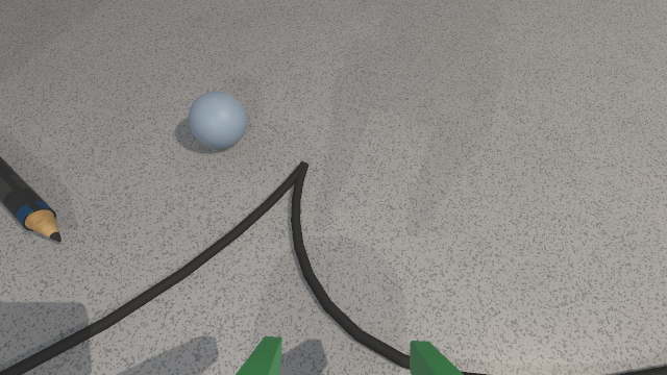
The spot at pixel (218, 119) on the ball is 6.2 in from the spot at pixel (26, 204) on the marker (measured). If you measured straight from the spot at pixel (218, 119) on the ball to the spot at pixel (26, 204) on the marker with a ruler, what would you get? 6.2 in
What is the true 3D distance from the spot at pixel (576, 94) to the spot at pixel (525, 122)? 3.5 in
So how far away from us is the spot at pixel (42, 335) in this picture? 8.5 in
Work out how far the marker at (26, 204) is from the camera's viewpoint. 9.7 in
